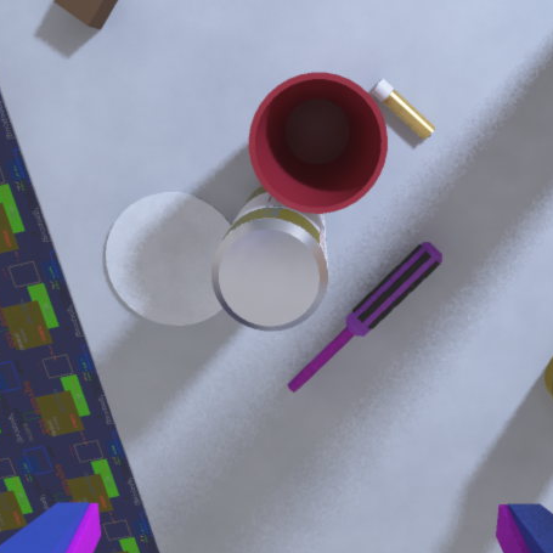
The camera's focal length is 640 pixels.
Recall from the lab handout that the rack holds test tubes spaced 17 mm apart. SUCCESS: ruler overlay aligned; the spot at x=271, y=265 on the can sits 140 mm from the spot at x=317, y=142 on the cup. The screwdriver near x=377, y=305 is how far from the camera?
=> 409 mm
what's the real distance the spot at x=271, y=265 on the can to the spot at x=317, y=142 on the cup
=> 140 mm
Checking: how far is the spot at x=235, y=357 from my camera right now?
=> 445 mm
